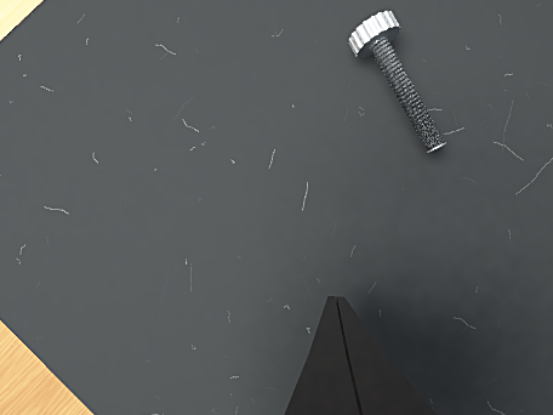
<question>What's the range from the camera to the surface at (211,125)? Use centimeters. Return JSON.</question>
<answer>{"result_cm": 14.2}</answer>
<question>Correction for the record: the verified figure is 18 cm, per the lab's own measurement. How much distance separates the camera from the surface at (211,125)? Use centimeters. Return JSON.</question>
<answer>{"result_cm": 18}</answer>
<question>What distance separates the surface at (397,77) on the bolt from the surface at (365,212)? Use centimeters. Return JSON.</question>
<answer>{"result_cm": 6.8}</answer>
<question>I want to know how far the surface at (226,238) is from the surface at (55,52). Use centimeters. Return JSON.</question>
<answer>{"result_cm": 13.6}</answer>
